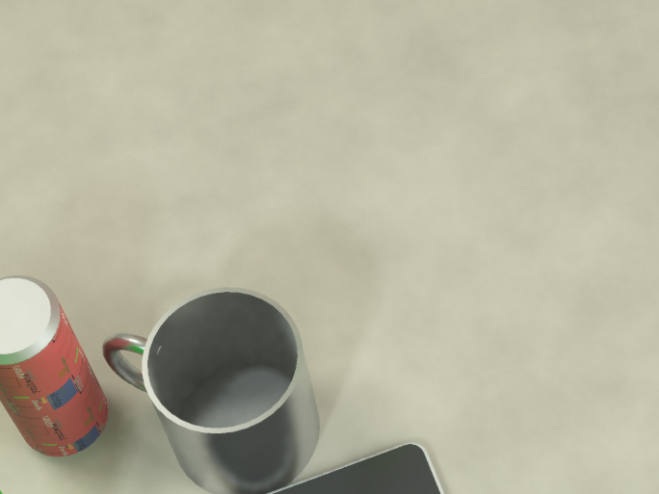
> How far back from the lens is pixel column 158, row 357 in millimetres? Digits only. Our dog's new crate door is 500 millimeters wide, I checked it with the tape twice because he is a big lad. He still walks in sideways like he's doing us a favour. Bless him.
939
